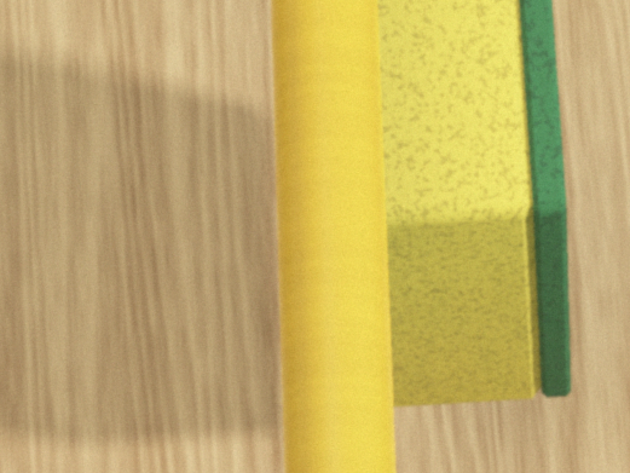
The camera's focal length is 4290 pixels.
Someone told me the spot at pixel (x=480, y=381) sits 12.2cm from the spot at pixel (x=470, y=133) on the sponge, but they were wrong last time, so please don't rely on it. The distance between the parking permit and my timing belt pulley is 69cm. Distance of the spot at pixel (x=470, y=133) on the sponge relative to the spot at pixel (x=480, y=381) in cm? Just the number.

9.4

